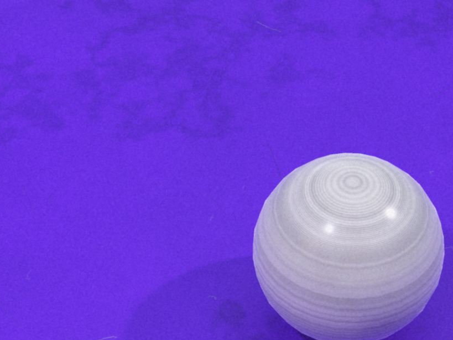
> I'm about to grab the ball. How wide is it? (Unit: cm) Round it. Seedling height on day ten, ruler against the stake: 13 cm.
6 cm
